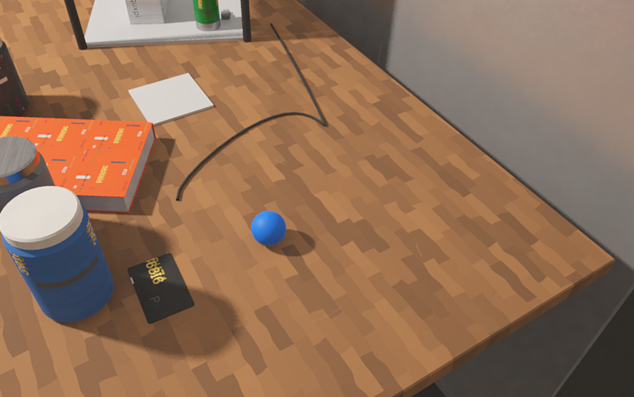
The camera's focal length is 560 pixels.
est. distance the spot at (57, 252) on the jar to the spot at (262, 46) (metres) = 0.61
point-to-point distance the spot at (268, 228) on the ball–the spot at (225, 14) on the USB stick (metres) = 0.57
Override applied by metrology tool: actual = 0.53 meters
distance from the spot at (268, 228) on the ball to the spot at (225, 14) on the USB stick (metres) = 0.53
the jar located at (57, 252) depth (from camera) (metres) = 0.49
